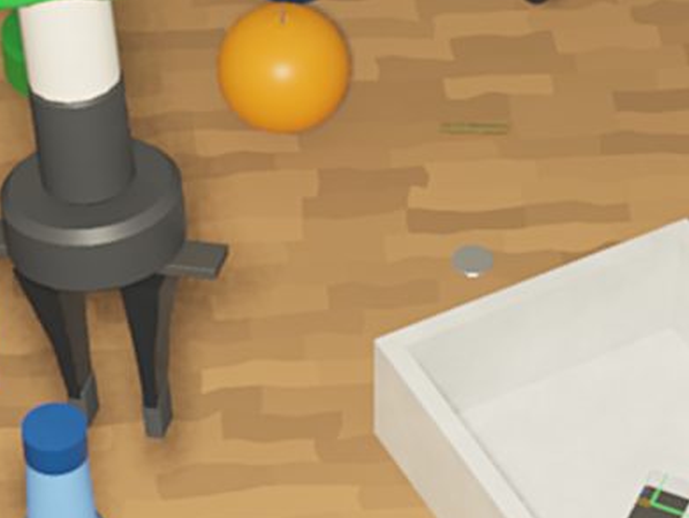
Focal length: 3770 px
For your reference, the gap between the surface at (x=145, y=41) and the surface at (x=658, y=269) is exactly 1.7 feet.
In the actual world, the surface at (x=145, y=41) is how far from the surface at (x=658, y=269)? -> 1.7 feet.
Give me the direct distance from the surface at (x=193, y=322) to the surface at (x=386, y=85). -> 1 foot.
